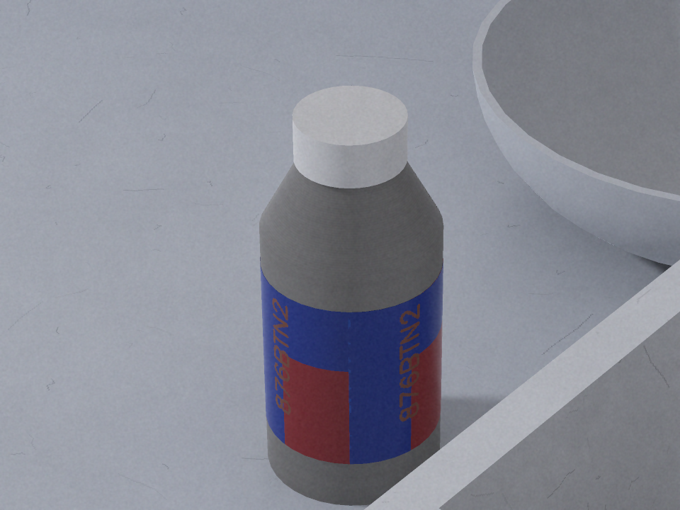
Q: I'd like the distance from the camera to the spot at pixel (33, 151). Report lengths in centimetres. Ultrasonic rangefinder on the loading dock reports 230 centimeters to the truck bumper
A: 80
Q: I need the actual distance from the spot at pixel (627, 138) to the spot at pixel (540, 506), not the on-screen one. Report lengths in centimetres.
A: 31
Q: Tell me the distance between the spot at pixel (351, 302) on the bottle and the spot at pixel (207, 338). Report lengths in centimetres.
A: 11
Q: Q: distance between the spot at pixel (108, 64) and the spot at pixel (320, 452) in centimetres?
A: 26
